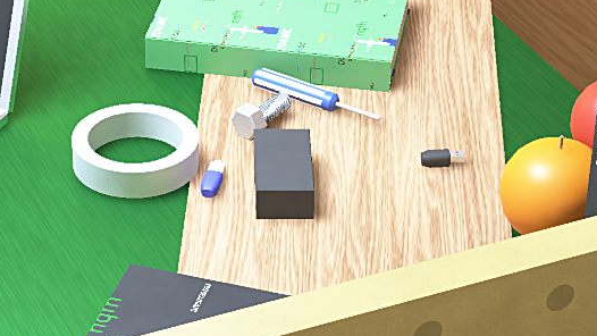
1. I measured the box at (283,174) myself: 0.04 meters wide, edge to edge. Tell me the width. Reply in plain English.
Edge to edge, the box at (283,174) spans 0.04 meters.
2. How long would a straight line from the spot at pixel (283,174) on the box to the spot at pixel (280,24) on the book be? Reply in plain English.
Measured point to point, the spot at pixel (283,174) on the box and the spot at pixel (280,24) on the book are 0.21 meters apart.
